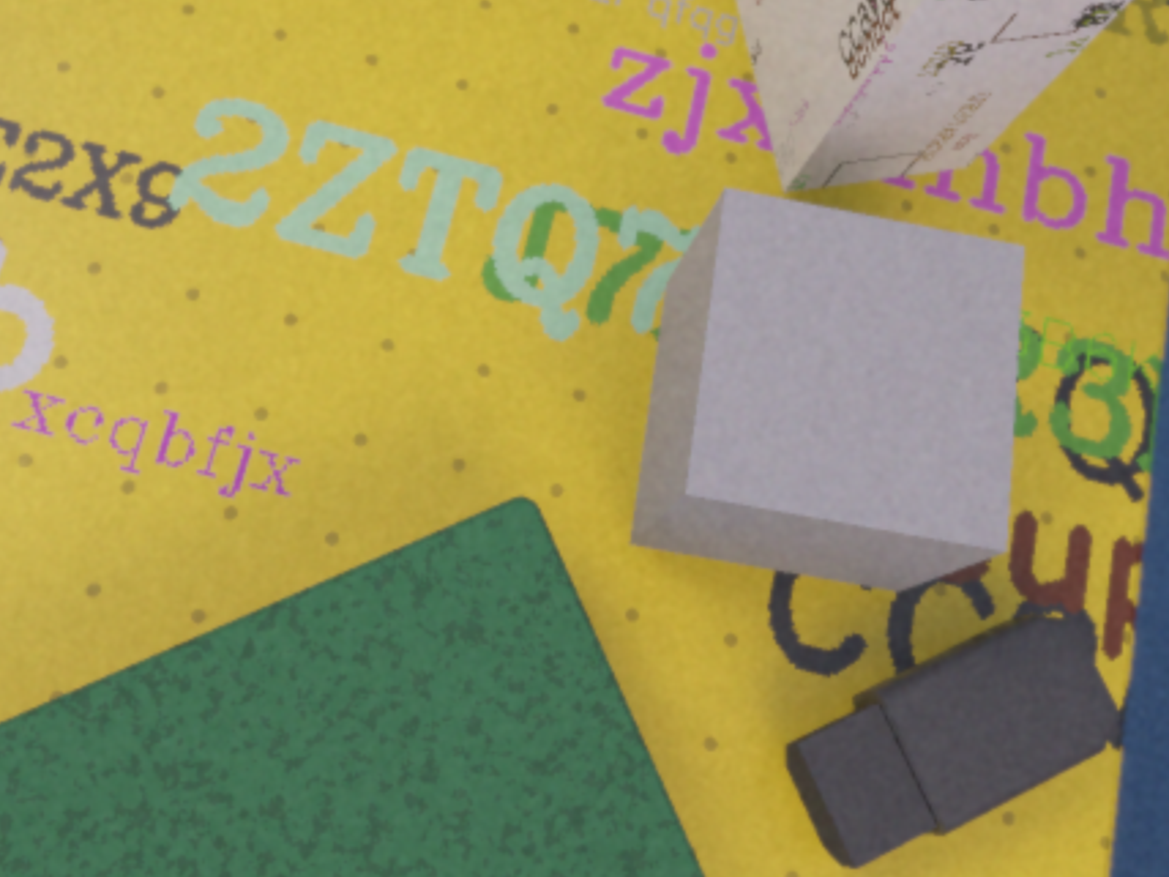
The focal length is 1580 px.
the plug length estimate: 55 millimetres
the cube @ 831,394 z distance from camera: 238 millimetres
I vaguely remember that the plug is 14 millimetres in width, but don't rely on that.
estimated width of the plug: 25 millimetres
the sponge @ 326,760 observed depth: 233 millimetres
